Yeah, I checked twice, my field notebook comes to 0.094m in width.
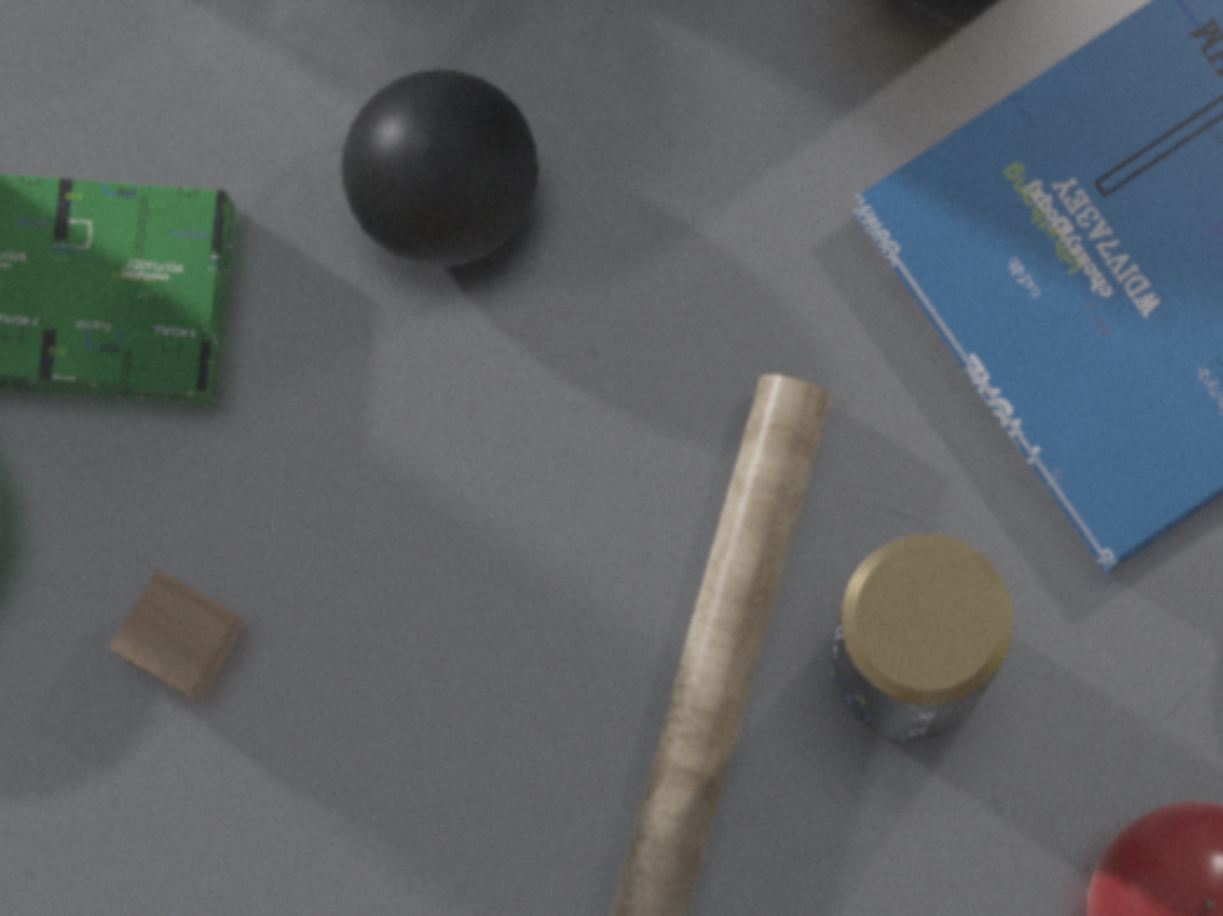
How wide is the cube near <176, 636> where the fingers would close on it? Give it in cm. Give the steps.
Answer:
Depth ≈ 150.8 cm
Edge pixels: (133, 609), (220, 660)
Apparent size = √((220 − 133)² + (660 − 609)²) = 101 px
Focal length ≈ 4560 px
Physical size = depth × apparent size / focal length = 150.8 × 101 / 4560 = 3.3 cm
